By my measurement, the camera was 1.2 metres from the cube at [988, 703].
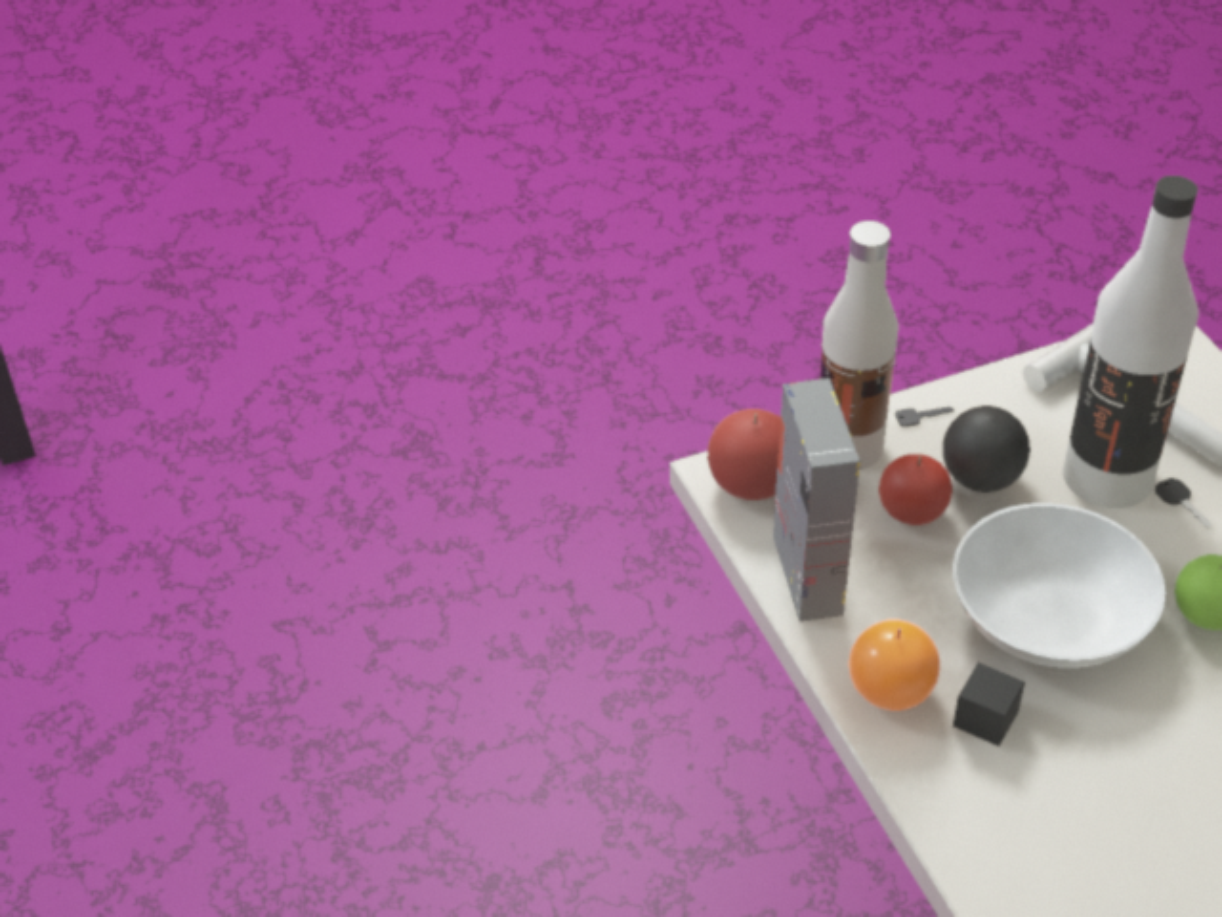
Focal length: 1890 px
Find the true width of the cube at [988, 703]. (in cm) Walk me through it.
Distance from the camera ≈ 120.0 cm (from the question)
Edge pixels: (962, 692), (1016, 716)
Apparent size = √((1016 - 962)² + (716 - 692)²) = 59 px
True size = distance from the camera × apparent size / focal length = 120.0 × 59 / 1890 = 3.7 cm
